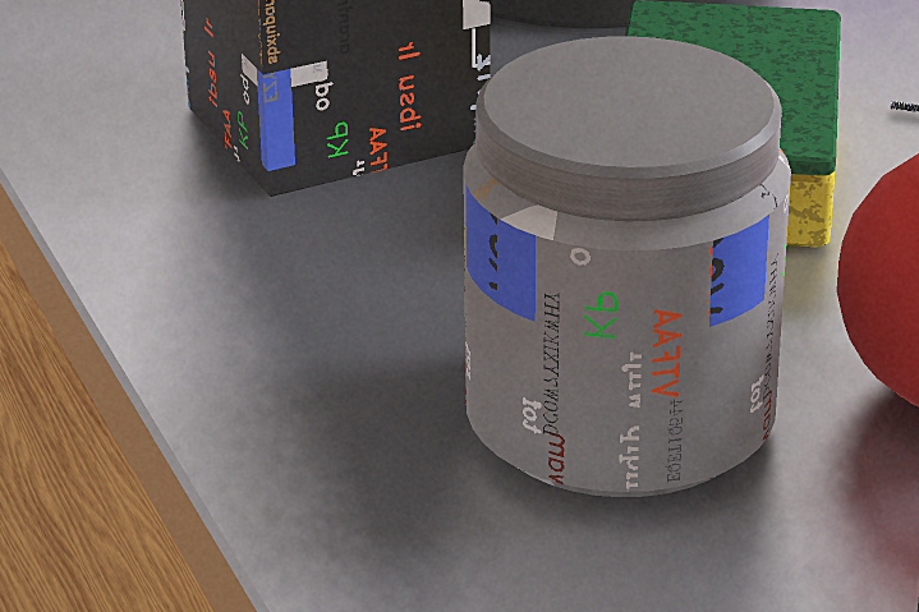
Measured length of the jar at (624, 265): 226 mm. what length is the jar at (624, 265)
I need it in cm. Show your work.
Actual size = 22.6 cm (as stated)
Answer: 22.6 cm
